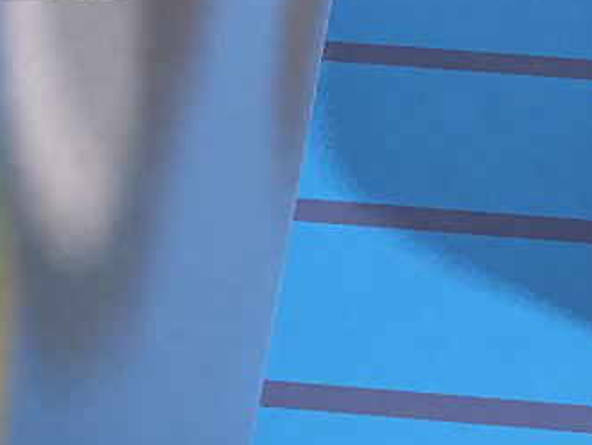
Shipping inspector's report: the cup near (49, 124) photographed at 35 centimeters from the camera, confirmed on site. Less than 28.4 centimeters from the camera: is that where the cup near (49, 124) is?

no

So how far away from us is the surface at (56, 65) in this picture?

around 34.2 centimeters

